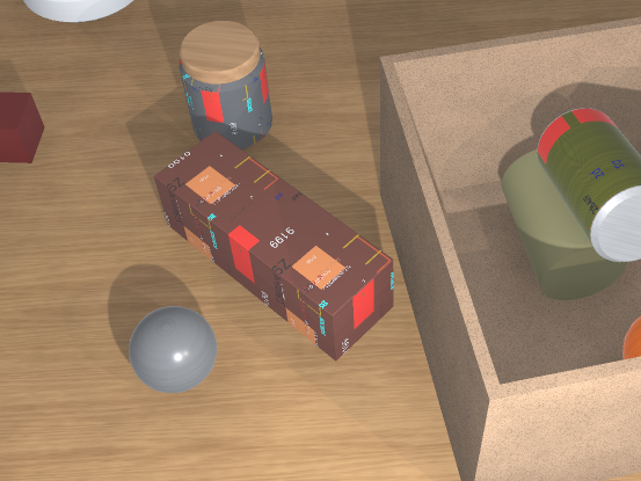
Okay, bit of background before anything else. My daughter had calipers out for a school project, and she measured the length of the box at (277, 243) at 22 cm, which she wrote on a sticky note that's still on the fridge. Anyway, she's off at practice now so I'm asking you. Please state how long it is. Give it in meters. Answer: 0.22
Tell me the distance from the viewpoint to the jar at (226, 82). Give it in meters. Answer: 0.846
